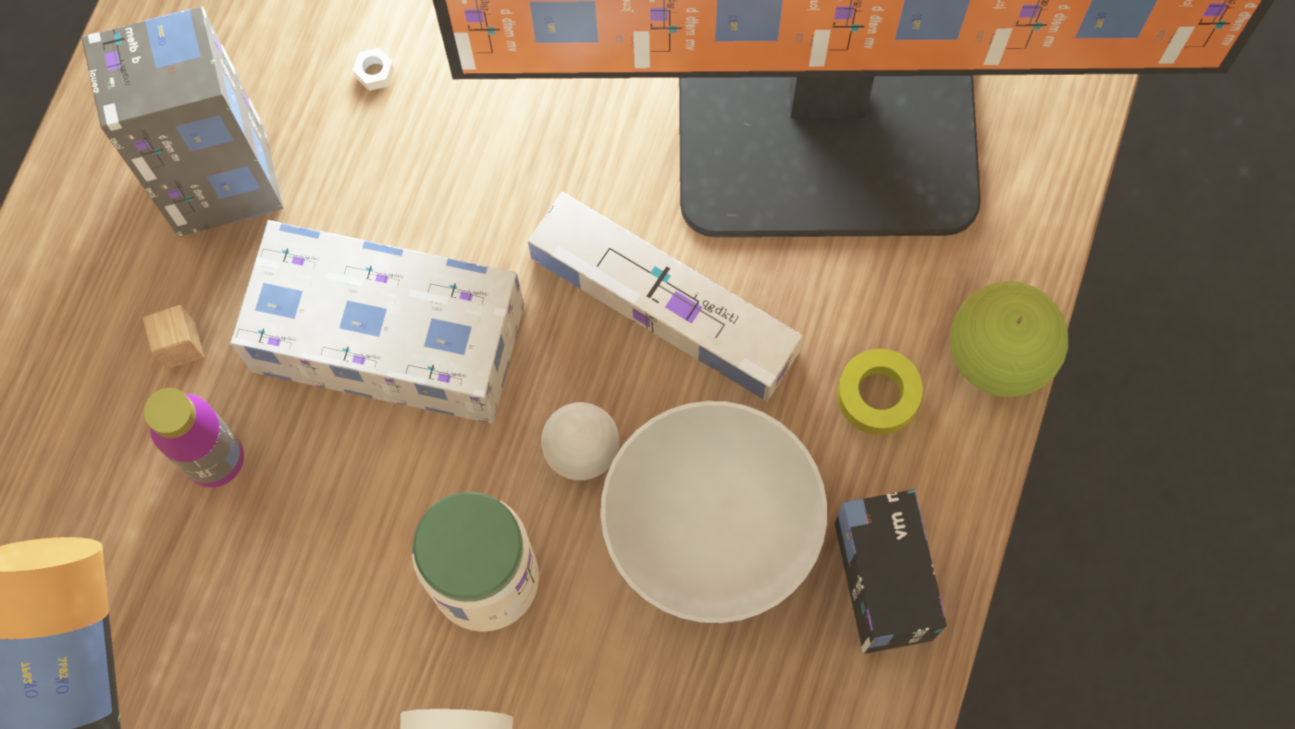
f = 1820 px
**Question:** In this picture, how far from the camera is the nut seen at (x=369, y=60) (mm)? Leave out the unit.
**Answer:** 1374

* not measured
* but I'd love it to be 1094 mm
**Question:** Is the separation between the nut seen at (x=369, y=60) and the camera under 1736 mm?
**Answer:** Yes.

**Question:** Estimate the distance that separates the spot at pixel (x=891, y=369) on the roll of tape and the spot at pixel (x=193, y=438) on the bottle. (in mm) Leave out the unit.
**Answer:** 480

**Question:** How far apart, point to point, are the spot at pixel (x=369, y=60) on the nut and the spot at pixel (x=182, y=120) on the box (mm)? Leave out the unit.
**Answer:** 228

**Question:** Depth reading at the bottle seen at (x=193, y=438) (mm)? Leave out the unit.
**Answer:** 1192

